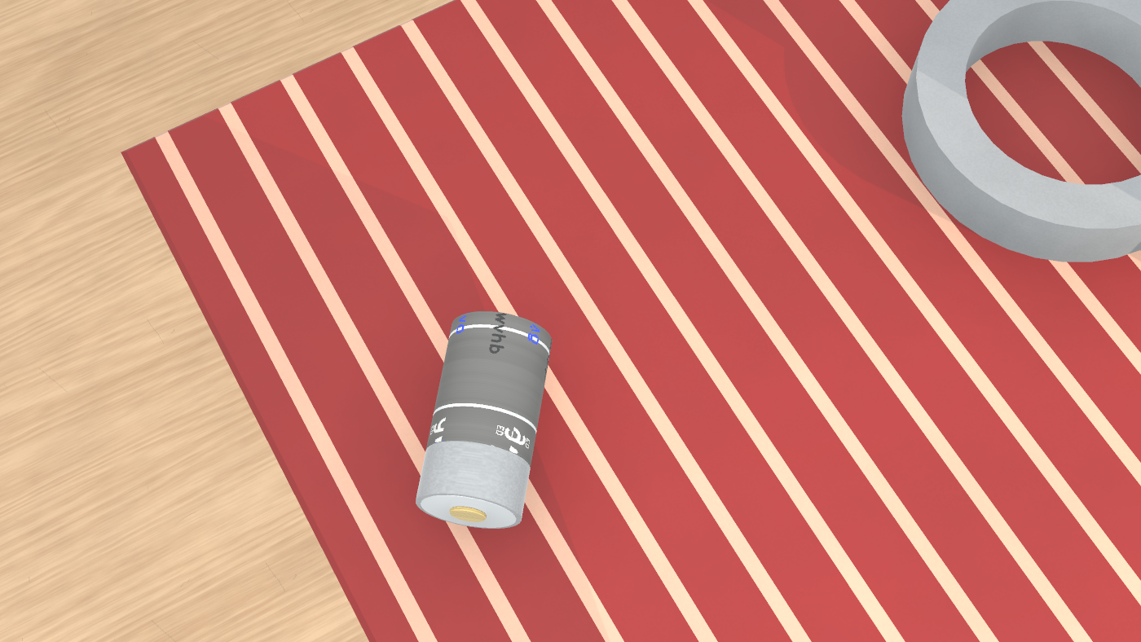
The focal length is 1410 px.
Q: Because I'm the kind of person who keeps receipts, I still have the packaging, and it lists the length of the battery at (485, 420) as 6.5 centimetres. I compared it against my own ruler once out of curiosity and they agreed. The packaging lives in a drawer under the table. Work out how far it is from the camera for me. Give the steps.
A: Actual size = 6.5 cm (from the question)
Endpoints: (465, 525), (503, 313)
Size in pixels = √((503 - 465)² + (525 - 313)²) = 215 px
Distance = focal length × actual size / size in pixels = 1410 × 6.5 / 215 = 42.6 cm
